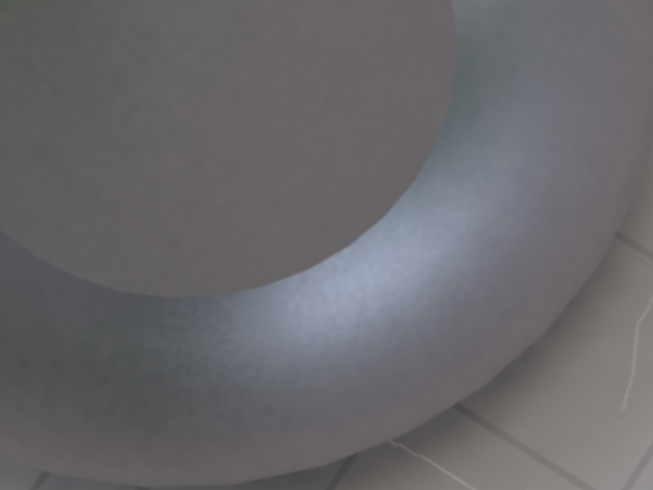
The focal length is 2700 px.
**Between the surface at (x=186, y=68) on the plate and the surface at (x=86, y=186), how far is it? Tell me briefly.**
Somewhere around 2.9 centimeters.

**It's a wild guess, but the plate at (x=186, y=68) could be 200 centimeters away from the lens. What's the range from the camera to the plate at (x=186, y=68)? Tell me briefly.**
It's 49 centimeters away.

